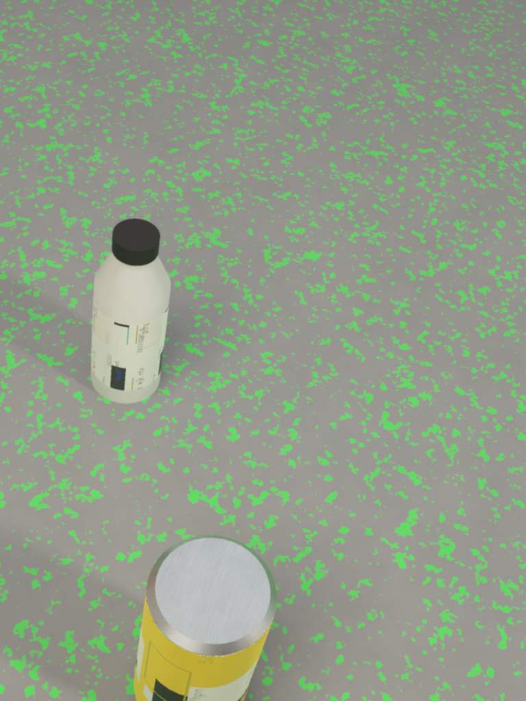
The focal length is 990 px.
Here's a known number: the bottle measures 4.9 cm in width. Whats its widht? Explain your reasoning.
Real size = 4.9 cm (given)
Answer: 4.9 cm
